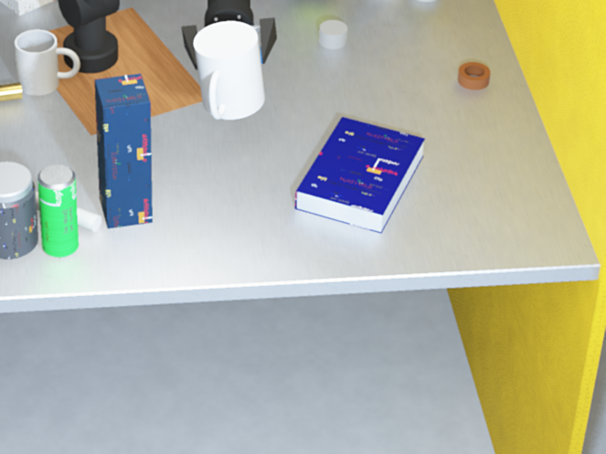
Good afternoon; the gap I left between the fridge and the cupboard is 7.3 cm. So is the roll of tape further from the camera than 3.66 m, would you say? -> no
